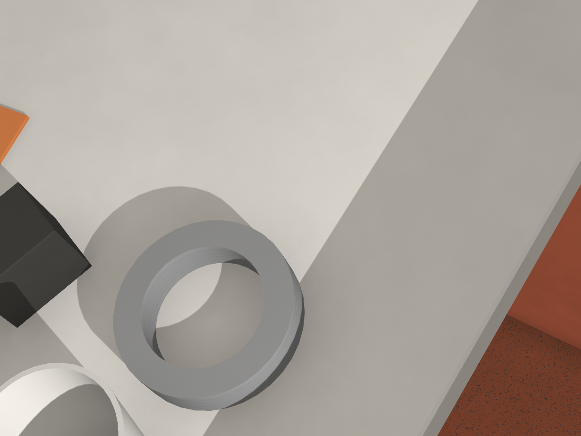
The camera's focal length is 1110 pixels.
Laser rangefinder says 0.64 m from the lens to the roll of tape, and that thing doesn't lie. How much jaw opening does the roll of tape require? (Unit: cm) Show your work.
Distance from the camera ≈ 64.0 cm, as given
Endpoints: (142, 383), (277, 248)
Size in the image = sqrt((277 - 142)^2 + (383 - 248)^2) = 191 px
Actual size = distance from the camera * size in the image / focal length = 64.0 * 191 / 1110 = 11.0 cm
